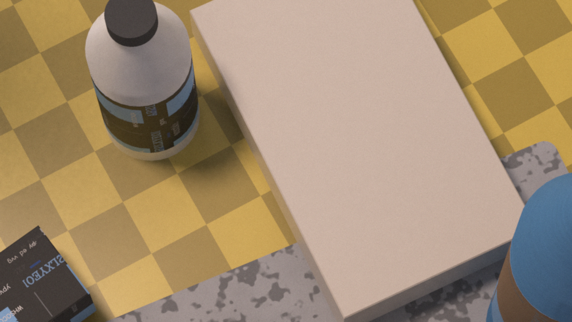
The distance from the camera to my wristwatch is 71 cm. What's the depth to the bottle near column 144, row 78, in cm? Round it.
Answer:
112
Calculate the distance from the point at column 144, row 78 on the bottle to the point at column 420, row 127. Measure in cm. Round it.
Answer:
19
